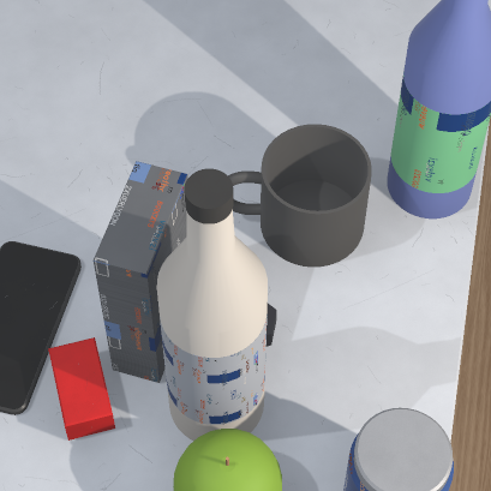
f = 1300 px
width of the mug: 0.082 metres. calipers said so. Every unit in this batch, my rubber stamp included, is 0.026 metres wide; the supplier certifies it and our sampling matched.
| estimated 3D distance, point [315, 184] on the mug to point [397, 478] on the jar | 0.237 metres |
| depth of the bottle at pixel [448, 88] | 0.723 metres |
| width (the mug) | 0.082 metres |
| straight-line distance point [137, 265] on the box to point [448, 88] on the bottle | 0.201 metres |
